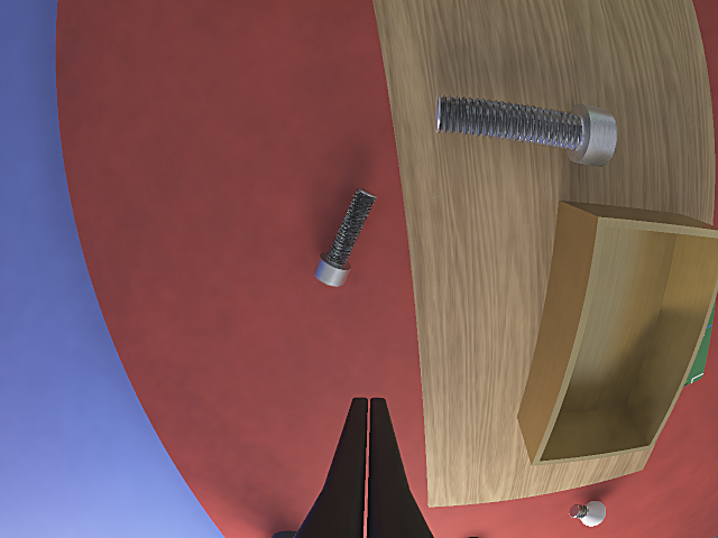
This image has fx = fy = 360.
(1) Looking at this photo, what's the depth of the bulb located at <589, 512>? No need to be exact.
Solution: 0.23 m
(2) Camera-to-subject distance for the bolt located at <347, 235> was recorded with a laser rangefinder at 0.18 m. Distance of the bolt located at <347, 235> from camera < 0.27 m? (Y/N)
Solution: Y
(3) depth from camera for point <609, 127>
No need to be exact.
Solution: 0.13 m
